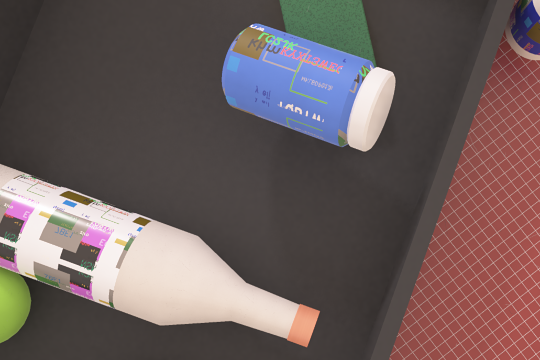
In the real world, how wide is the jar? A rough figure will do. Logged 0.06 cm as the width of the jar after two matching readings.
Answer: That 0.06 cm doesn't fit this picture. I'd estimate 0.06m.
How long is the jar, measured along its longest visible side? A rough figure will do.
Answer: about 0.13m
